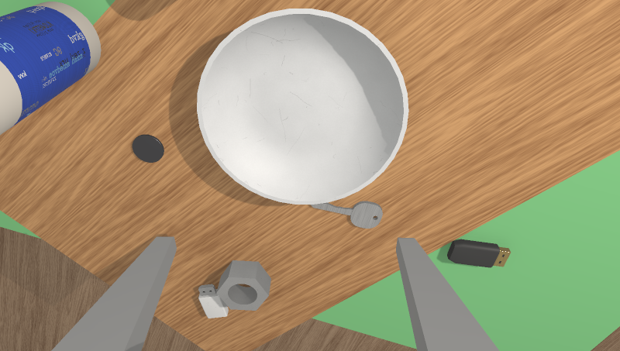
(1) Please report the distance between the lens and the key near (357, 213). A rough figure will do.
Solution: Somewhere near 0.34m.
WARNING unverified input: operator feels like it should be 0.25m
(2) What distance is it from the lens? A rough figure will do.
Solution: 0.34m from the camera.
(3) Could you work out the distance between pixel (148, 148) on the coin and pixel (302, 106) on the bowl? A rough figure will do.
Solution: About 0.12m.
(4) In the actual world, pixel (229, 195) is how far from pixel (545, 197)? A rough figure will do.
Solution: Close to 0.24m.
